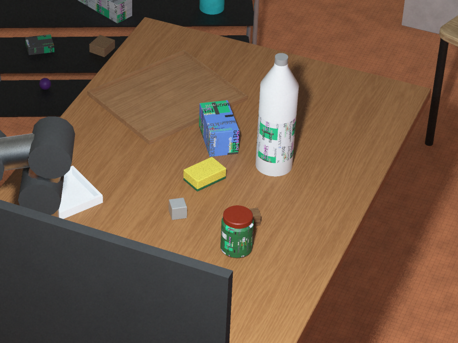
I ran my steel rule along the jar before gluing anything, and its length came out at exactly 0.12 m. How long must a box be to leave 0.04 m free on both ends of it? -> 0.2 m
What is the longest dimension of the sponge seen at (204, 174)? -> around 0.1 m
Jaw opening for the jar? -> around 0.07 m
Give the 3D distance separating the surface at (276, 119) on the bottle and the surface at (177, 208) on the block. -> around 0.32 m
